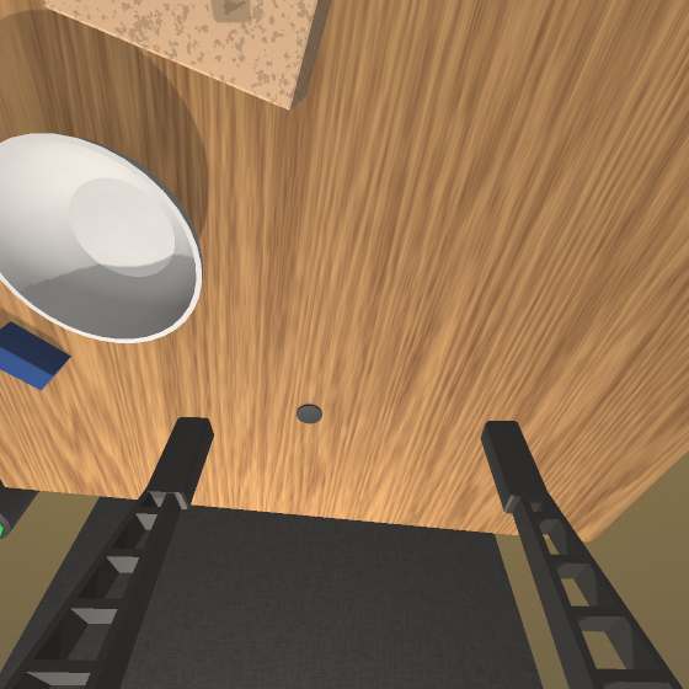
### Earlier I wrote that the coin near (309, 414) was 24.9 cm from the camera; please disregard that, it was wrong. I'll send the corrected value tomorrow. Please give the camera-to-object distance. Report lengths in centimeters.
approx. 32.5 cm

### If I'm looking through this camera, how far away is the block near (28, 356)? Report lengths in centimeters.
approx. 26.8 cm

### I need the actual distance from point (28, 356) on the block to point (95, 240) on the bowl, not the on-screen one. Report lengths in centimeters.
approx. 10.3 cm

